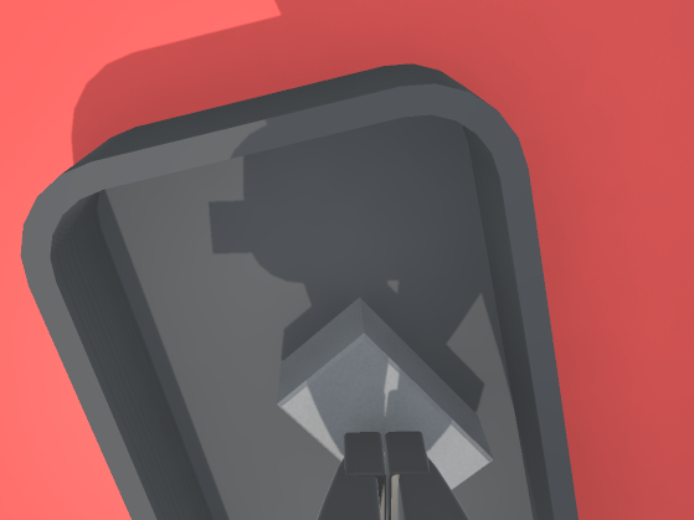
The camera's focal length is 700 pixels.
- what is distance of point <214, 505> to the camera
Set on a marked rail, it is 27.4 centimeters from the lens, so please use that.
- 27.4 centimeters.
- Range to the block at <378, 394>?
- Depth: 22.4 centimeters.
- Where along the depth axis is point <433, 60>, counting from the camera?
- 21.7 centimeters.
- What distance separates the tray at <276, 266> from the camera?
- The depth is 23.7 centimeters.
